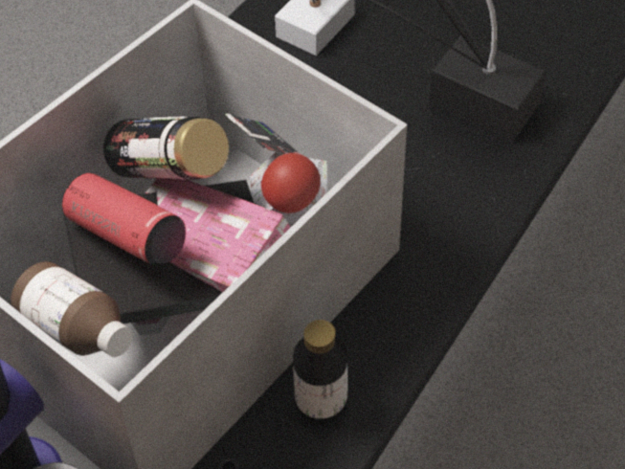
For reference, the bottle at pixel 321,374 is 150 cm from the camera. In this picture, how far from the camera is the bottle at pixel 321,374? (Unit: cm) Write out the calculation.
Depth: about 150.0 cm (as stated)
No estimate is needed, so the answer is 150.0 cm.
